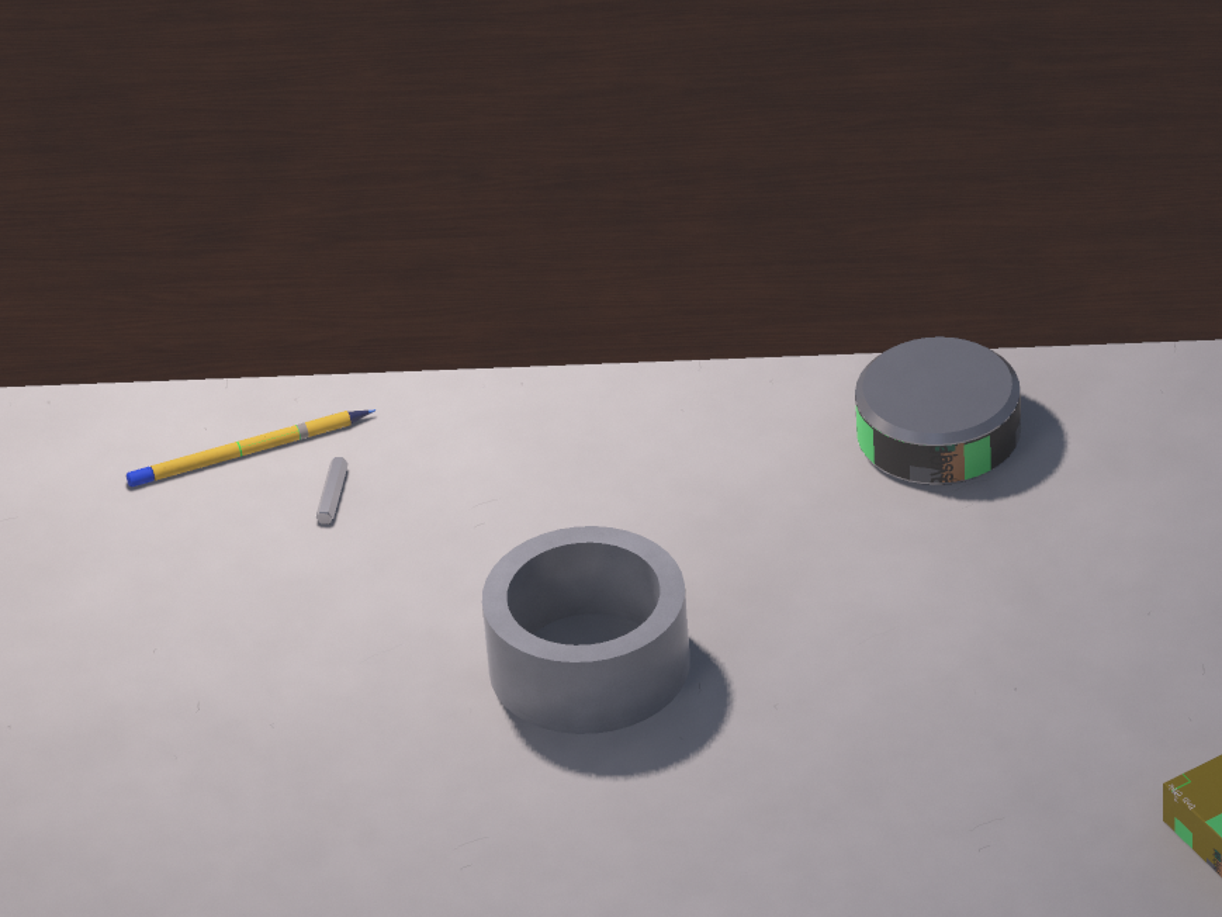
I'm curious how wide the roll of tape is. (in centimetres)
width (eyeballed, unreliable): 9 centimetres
10 centimetres
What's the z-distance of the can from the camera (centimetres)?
320 centimetres
